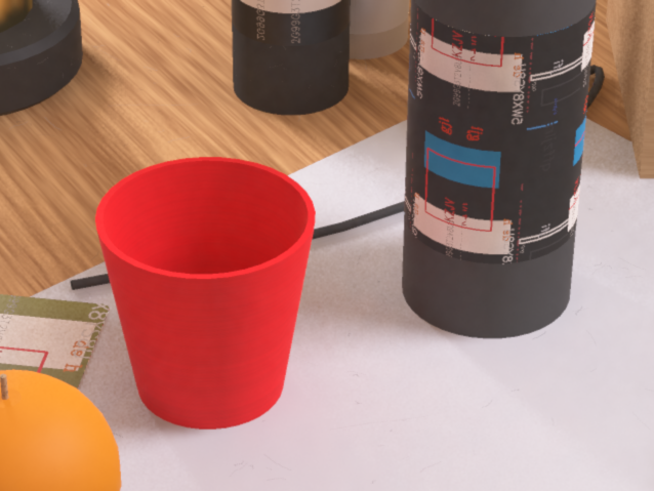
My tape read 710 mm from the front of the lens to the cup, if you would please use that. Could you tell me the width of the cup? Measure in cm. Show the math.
Depth ≈ 71.0 cm, as given
Edge pixels: (108, 273), (297, 309)
Apparent span = √((297 − 108)² + (309 − 273)²) = 192 px
Focal length ≈ 2230 px
True span = depth × apparent span ÷ focal length = 71.0 × 192 ÷ 2230 = 6.1 cm
